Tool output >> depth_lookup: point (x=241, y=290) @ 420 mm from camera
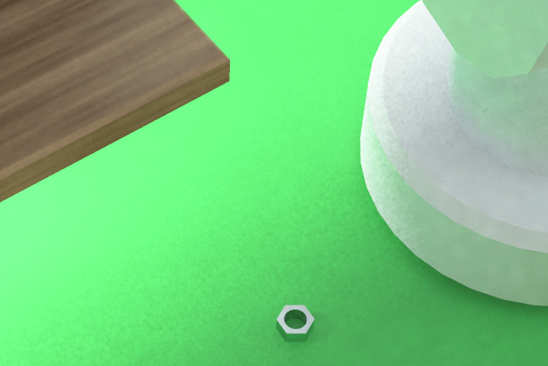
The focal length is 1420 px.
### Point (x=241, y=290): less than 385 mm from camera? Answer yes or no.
no

